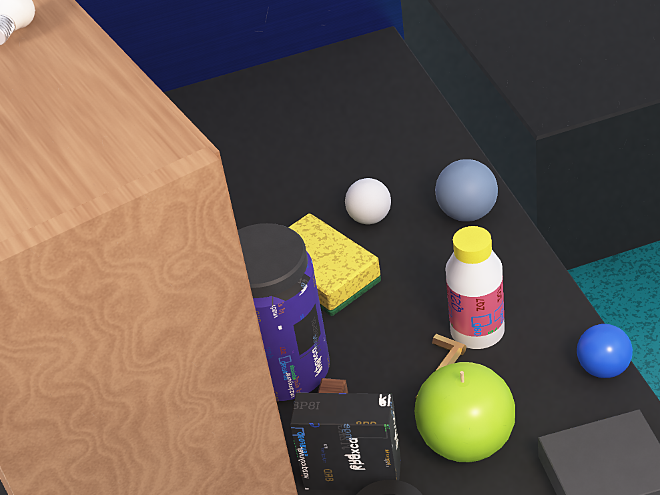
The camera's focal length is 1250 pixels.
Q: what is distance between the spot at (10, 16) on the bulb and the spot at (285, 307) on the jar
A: ~12.3 inches.
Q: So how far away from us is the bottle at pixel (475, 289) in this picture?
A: ~39.2 inches.
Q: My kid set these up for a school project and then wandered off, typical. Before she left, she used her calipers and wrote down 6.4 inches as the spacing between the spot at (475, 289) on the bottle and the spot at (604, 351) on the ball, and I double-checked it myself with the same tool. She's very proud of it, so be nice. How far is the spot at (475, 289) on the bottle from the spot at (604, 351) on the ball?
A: 6.4 inches.
